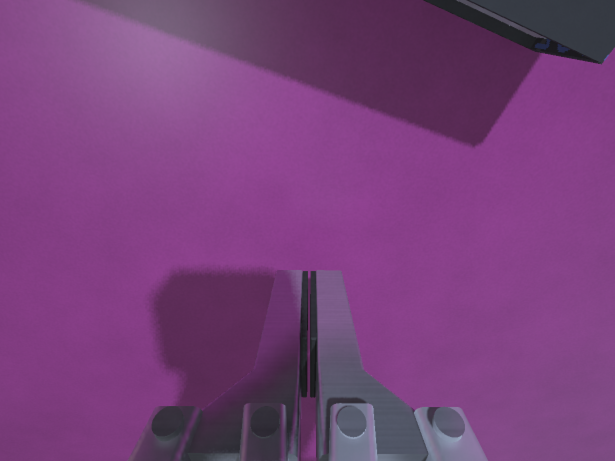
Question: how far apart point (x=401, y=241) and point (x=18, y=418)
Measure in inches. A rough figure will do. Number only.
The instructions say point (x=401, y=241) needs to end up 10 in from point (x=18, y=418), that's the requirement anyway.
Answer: 8

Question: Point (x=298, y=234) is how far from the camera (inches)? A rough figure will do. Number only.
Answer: 4

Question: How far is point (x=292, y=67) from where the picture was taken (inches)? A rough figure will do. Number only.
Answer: 3

